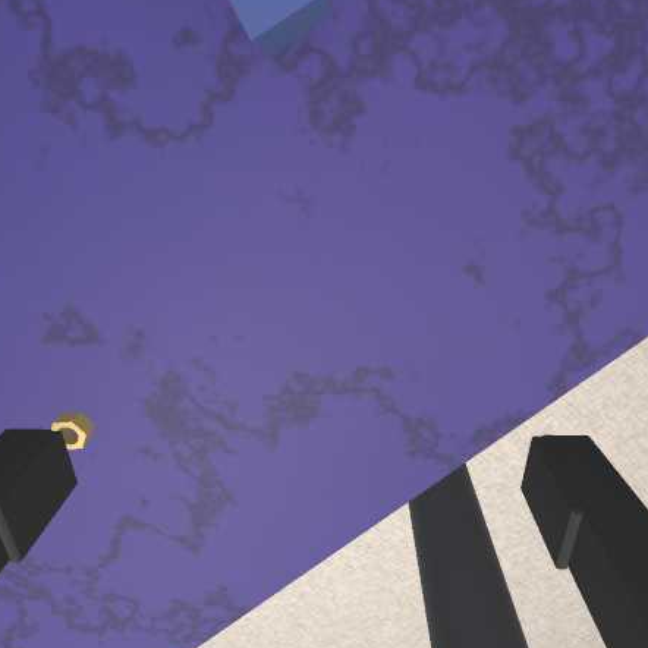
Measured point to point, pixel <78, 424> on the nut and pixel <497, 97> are 28 centimeters apart.
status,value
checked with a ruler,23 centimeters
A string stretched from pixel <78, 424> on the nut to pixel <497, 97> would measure 23 centimeters.
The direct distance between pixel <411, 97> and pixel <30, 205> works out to 16 centimeters.
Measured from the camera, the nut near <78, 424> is 23 centimeters away.
